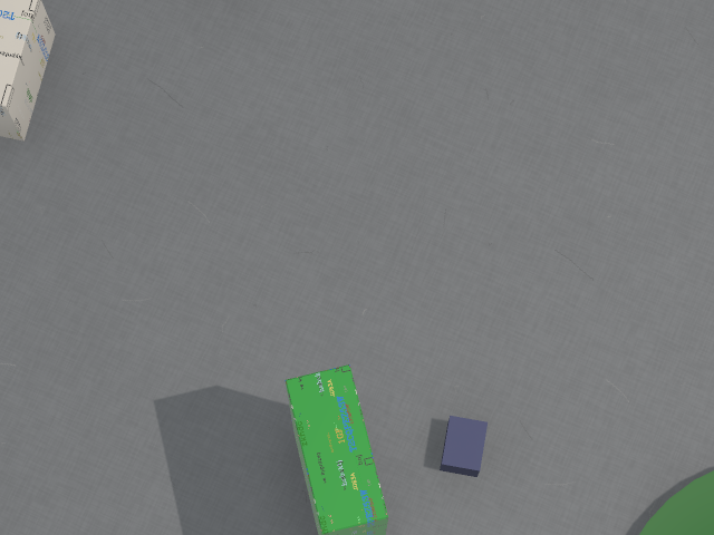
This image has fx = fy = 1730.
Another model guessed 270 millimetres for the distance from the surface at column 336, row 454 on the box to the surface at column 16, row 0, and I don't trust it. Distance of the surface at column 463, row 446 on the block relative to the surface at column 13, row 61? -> 397 millimetres
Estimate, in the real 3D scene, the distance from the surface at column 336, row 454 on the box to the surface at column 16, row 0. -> 413 millimetres
